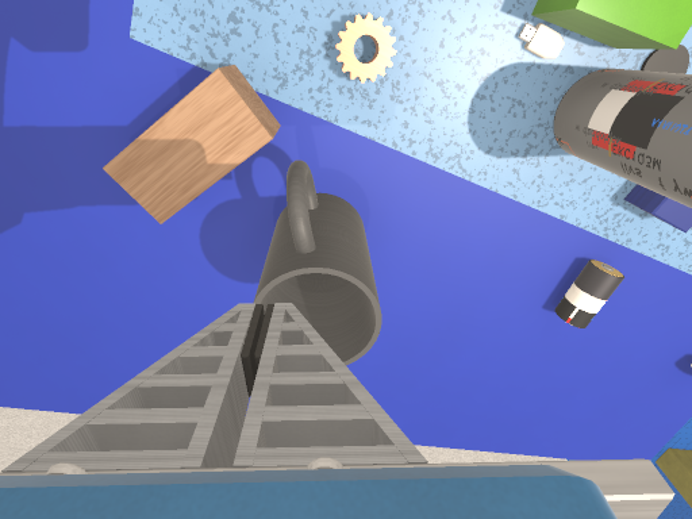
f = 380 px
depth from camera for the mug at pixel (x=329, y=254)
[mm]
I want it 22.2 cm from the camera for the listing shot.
188 millimeters.
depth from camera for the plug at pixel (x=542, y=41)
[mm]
220 millimeters.
